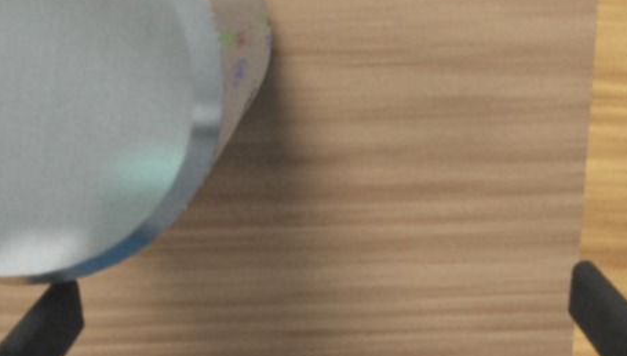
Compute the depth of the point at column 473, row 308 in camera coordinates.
0.232m
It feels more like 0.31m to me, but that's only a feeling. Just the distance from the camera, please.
0.232m
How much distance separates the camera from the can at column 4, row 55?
0.096m
